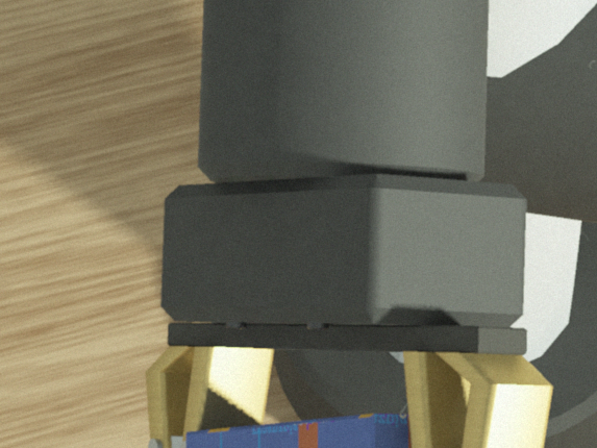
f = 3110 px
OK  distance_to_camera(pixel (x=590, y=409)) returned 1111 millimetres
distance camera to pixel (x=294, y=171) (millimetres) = 705
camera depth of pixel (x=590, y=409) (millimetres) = 1111
